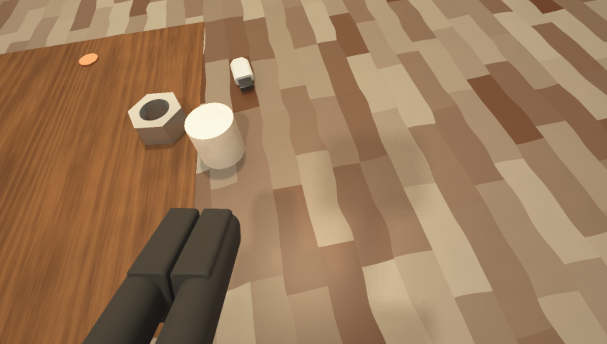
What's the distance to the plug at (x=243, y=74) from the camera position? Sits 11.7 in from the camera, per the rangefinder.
11.7 in.

